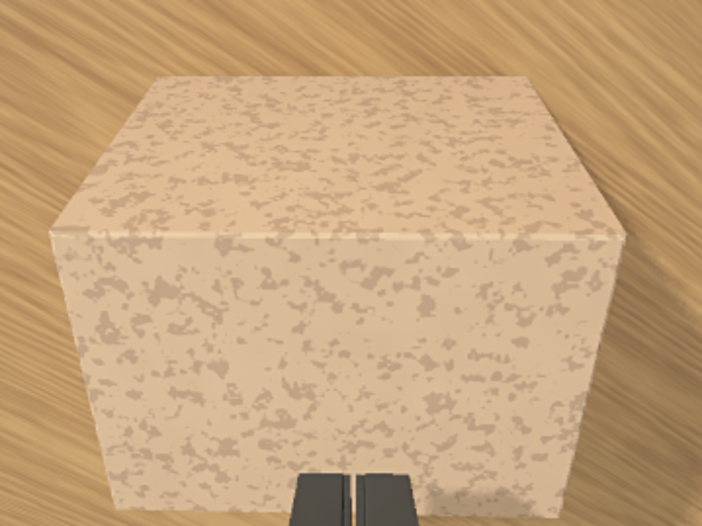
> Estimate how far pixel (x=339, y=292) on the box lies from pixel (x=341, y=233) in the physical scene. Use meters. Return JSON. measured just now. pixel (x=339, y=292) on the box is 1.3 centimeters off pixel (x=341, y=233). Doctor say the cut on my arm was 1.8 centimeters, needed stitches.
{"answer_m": 0.013}
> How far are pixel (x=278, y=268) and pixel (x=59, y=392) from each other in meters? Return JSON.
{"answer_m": 0.185}
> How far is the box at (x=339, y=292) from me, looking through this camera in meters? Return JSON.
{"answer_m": 0.147}
